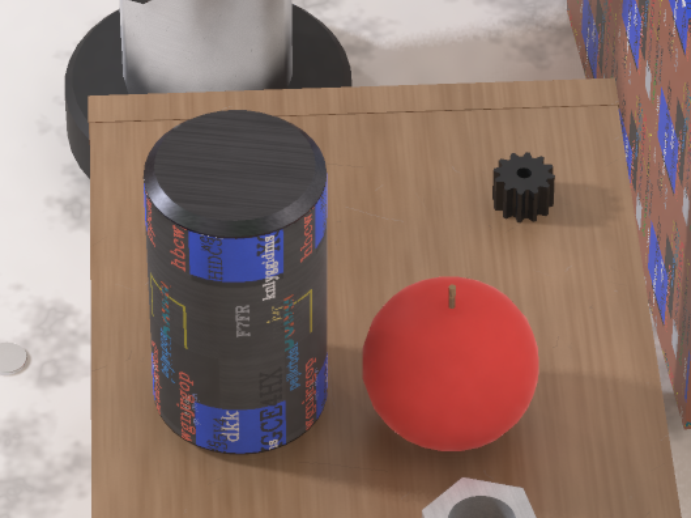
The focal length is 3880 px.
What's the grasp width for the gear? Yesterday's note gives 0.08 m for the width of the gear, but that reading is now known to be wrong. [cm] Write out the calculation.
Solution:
Depth ~ 153.4 cm
Edges: (493, 187), (554, 187)
Size in pixels = 554 - 493 = 61 px
Real size = depth * size in pixels / focal length = 153.4 * 61 / 3880 = 2.4 cm
